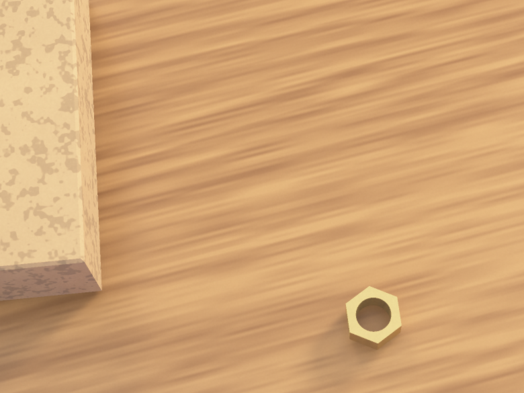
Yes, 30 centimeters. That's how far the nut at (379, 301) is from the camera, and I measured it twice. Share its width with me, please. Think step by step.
Distance = 30.0 cm (as stated)
Edge pixels: (347, 321), (399, 314)
Size in pixels = √((399 − 347)² + (321 − 314)²) = 52 px
Focal length ≈ 1270 px
Physical size = distance × size in pixels / focal length = 30.0 × 52 / 1270 = 1.2 cm
